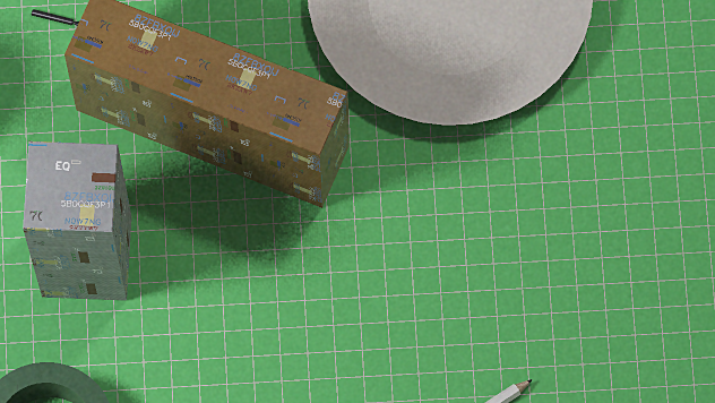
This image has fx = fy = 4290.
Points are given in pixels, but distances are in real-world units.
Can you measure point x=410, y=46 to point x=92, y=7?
0.29 meters.
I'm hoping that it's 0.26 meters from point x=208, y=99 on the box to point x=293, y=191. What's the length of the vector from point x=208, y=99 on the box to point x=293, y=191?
0.15 meters.
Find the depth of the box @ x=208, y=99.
3.35 meters.
